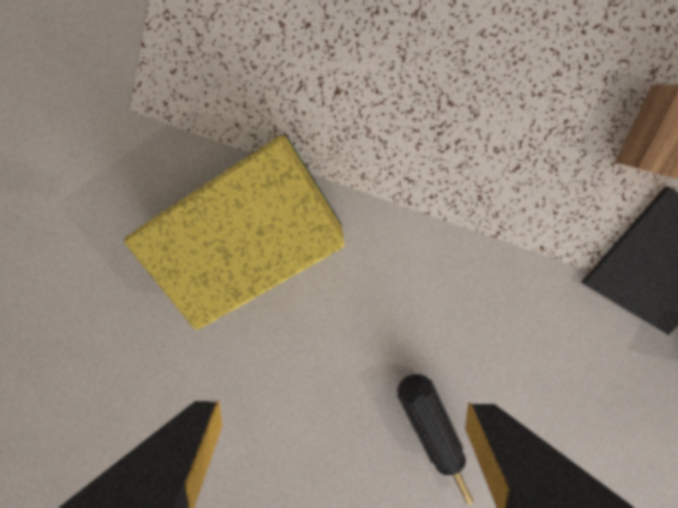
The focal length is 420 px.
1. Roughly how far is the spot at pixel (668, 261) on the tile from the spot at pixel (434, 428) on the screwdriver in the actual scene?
It comes to 161 mm.
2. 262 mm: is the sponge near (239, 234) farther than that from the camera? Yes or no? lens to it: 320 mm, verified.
yes
